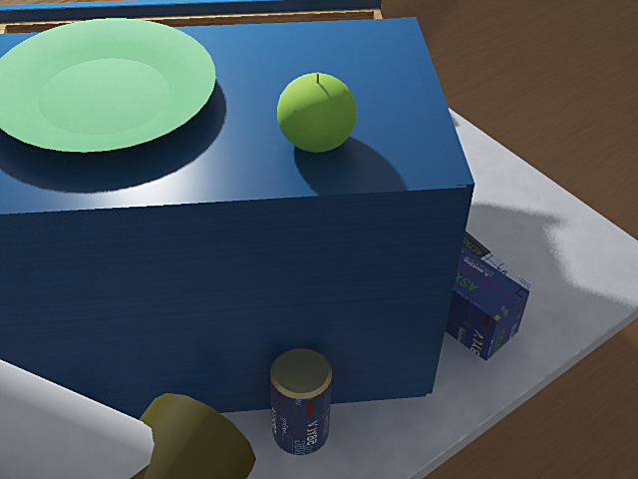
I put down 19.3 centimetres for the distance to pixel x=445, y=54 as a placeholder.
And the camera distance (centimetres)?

284.6

